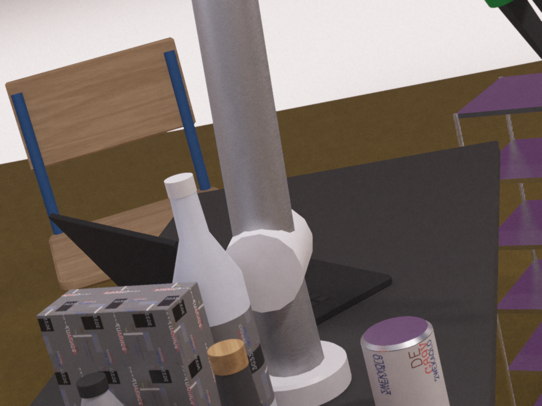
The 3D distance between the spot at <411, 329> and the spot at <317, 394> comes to 17 centimetres.
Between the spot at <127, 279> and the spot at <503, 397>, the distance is 121 centimetres.
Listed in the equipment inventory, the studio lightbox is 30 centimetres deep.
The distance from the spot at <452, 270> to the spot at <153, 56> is 148 centimetres.
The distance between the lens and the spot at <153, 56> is 292 centimetres.
